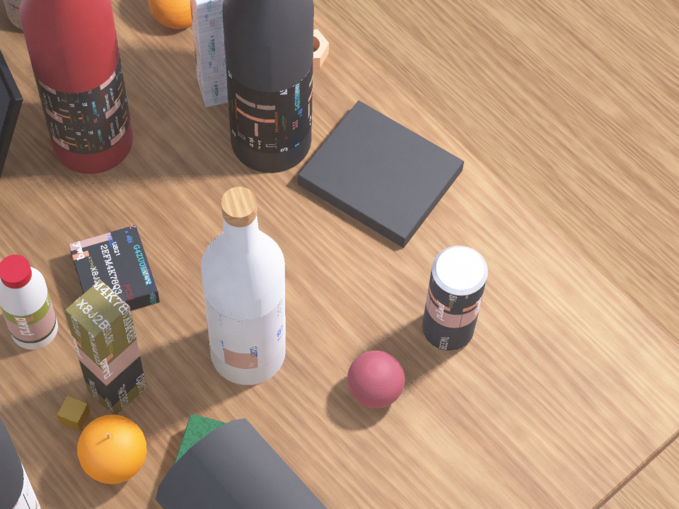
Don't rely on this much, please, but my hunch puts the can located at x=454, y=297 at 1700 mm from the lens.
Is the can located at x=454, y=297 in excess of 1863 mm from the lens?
No.

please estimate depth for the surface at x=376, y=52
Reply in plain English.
Relative to the camera, the surface at x=376, y=52 sits at a depth of 2770 mm.

